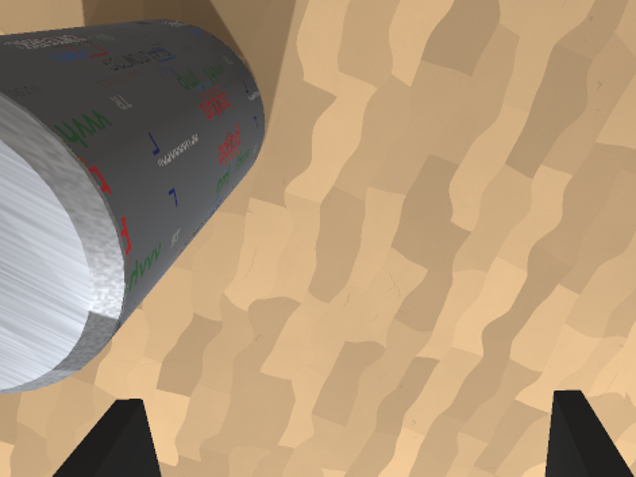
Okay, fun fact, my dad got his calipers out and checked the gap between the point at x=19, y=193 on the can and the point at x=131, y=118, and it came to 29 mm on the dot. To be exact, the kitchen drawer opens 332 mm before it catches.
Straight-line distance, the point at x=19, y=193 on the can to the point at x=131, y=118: 29 mm.
